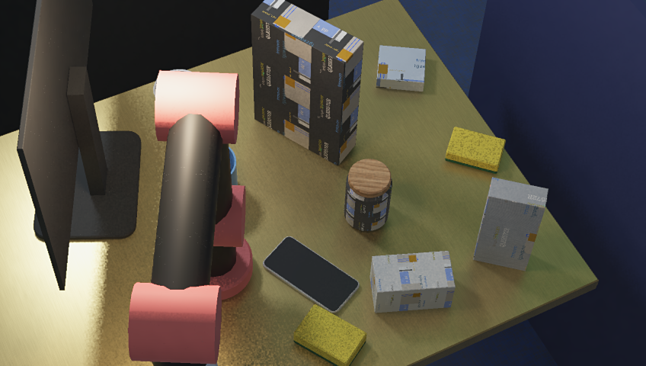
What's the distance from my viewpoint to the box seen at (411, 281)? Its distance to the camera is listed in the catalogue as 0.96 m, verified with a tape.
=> 0.96 m
